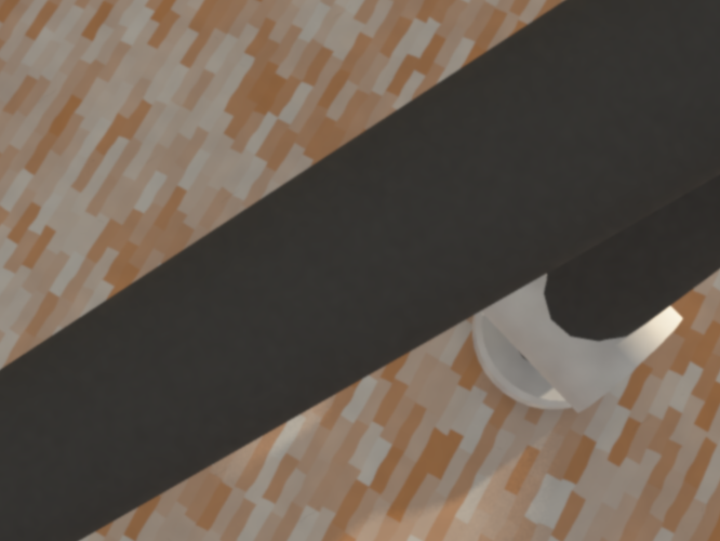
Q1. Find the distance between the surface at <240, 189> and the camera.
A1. 0.66 metres

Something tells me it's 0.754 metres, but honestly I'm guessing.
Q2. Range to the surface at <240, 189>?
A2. 0.66 metres

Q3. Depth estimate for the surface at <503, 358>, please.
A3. 0.592 metres

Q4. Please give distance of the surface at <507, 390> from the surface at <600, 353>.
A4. 0.113 metres

